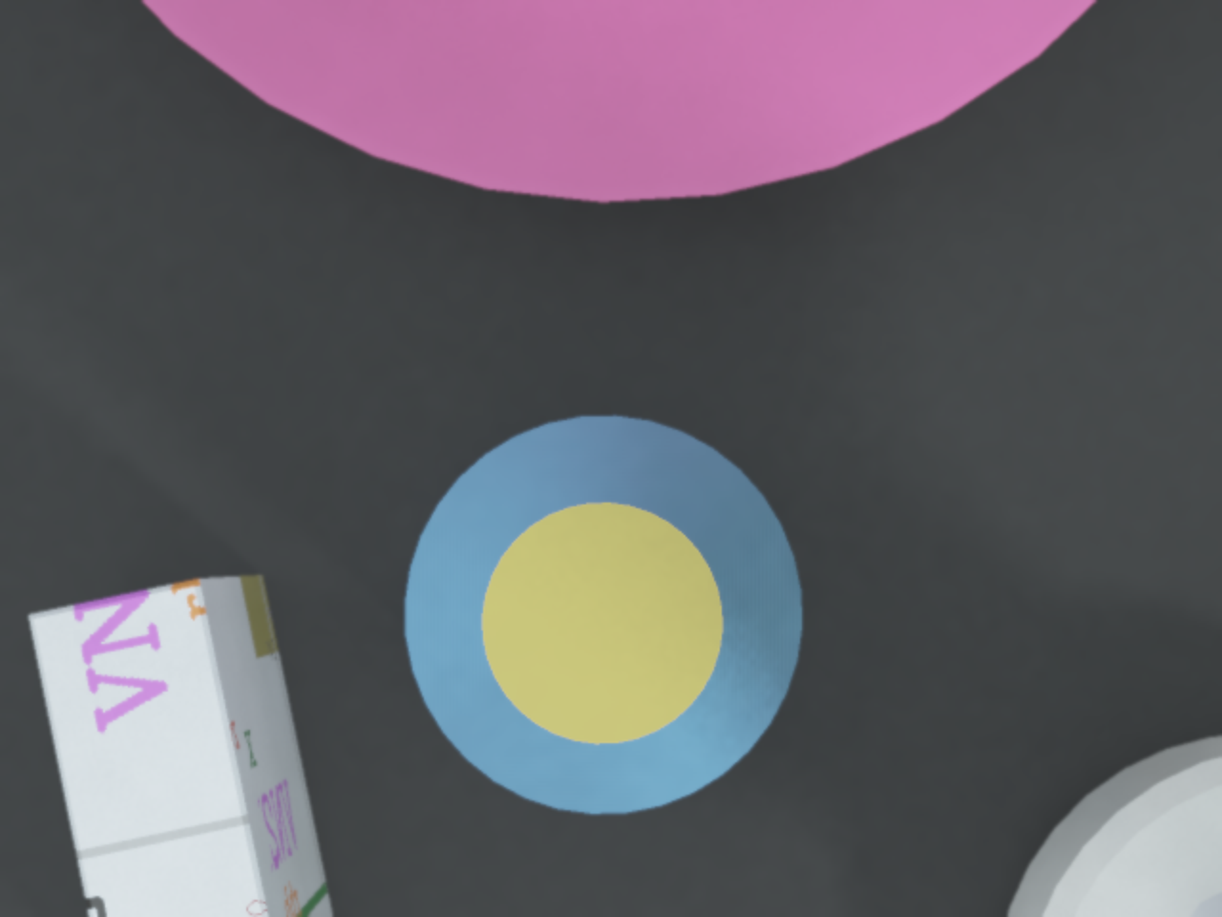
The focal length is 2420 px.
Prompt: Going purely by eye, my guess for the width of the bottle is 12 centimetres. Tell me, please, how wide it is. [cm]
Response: 5.6 centimetres.

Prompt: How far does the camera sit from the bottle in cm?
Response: 30.1 centimetres.

